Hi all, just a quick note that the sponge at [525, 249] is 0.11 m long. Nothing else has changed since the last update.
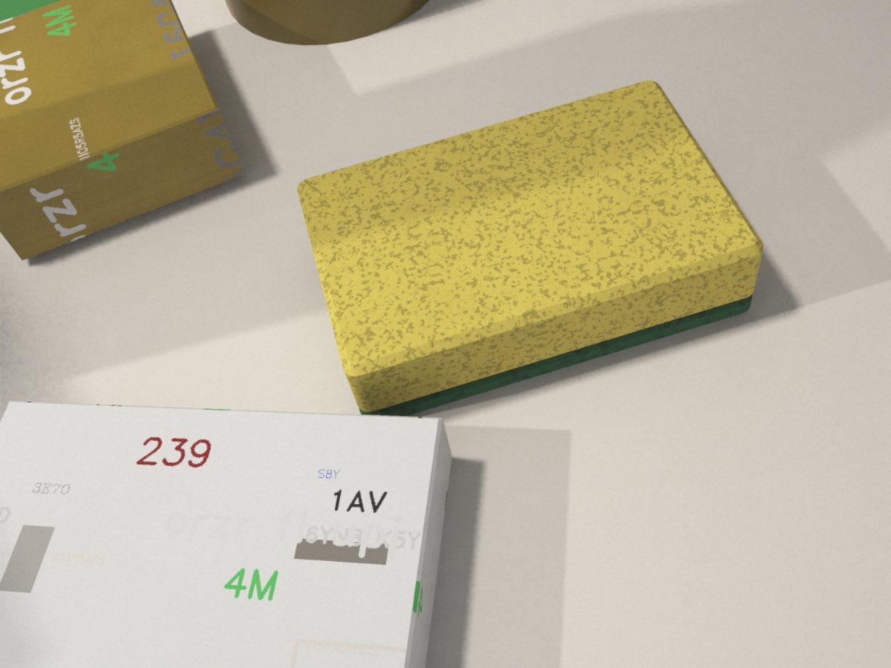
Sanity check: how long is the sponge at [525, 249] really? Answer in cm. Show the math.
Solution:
Real size ≈ 11.0 cm (given)
Answer: 11.0 cm
